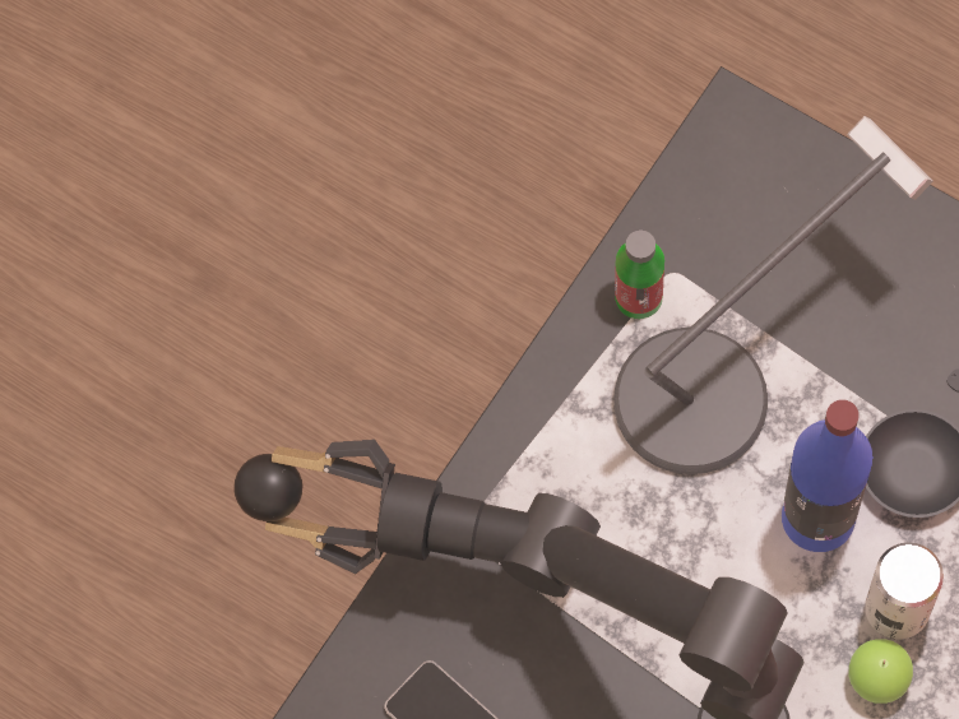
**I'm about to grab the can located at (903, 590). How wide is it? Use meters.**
0.06 metres.

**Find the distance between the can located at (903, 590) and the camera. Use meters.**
2.69 metres.

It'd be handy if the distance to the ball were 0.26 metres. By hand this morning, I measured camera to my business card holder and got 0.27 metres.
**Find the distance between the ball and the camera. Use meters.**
2.7 metres.

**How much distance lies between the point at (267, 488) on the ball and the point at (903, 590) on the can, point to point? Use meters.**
0.62 metres.

